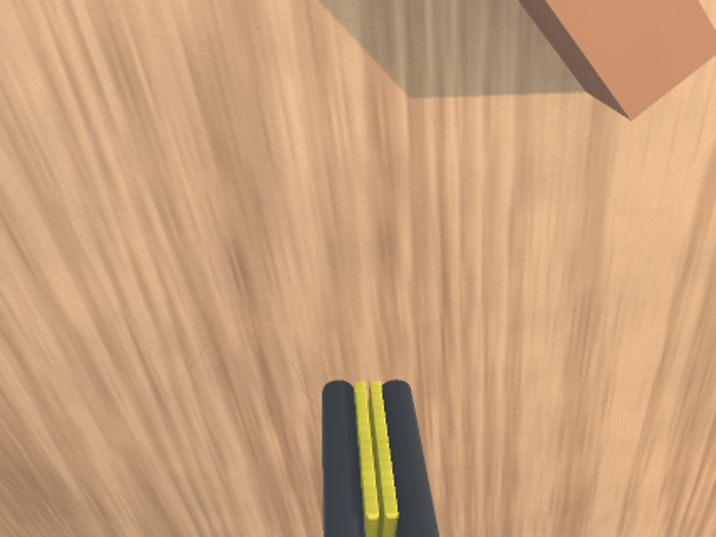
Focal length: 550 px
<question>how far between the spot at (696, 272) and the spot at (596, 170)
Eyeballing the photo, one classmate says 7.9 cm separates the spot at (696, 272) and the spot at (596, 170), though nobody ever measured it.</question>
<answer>About 6.7 cm.</answer>
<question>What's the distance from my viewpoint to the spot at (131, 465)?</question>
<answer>About 24.9 cm.</answer>
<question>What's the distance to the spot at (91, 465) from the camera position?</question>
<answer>About 24.7 cm.</answer>
